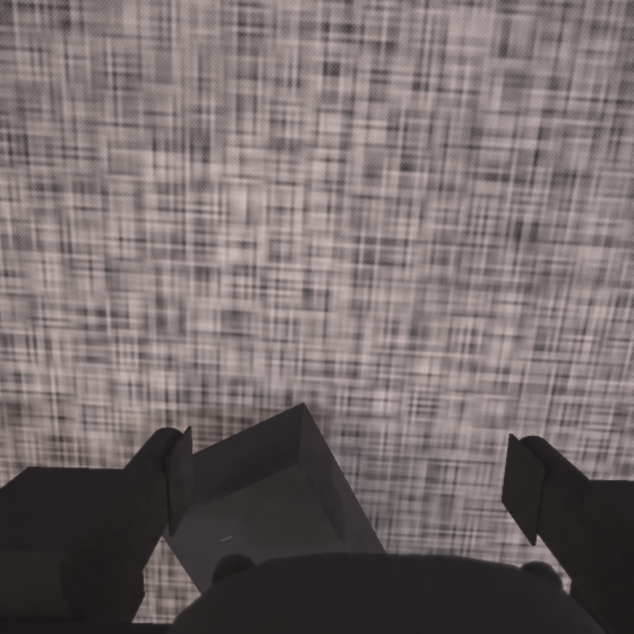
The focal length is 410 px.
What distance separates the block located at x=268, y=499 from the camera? about 10.5 cm
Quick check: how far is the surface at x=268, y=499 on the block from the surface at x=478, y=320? about 8.3 cm
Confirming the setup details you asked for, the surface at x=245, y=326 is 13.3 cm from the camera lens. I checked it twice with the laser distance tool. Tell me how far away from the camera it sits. 13.3 cm
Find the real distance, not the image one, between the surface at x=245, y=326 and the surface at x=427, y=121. about 8.3 cm
